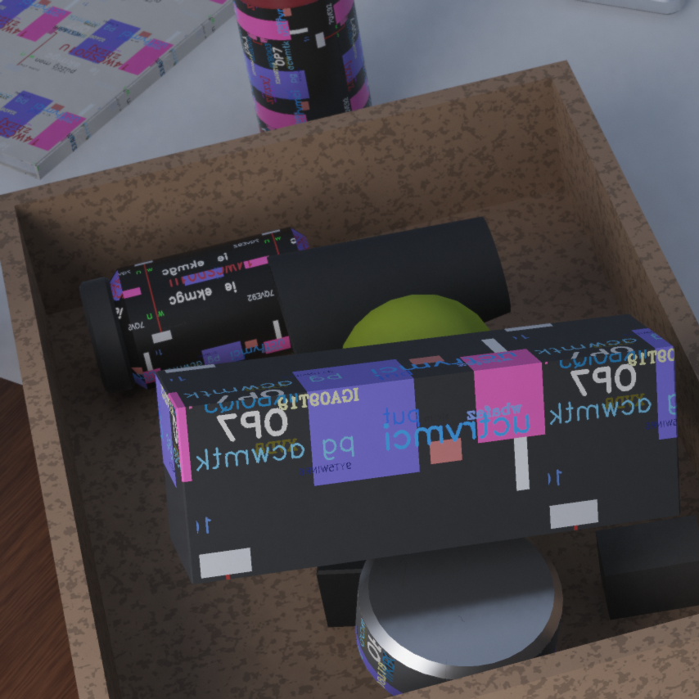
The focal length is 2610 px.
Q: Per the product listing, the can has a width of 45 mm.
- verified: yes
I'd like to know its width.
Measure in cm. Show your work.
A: Real span ≈ 4.5 cm (your figure)
There's nothing to calculate: the width is 4.5 cm.
